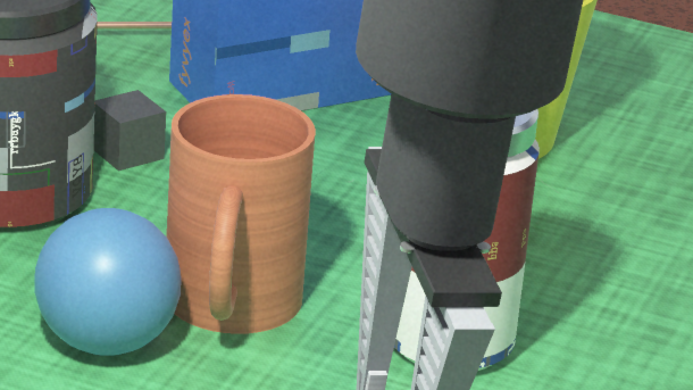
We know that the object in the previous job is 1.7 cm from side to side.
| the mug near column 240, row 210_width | 6 cm. |
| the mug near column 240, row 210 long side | 11 cm. |
